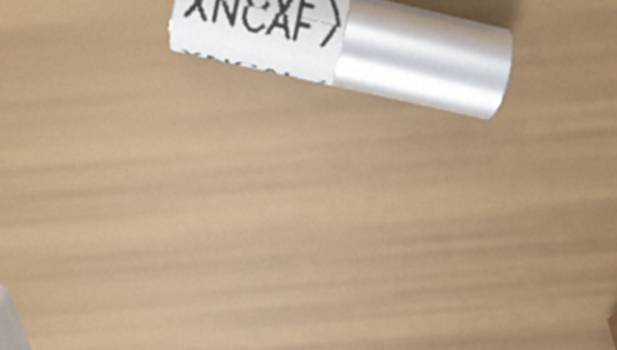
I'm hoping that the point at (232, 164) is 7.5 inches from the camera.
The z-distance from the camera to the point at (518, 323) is 7.1 inches.
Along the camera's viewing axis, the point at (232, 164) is 6.4 inches out.
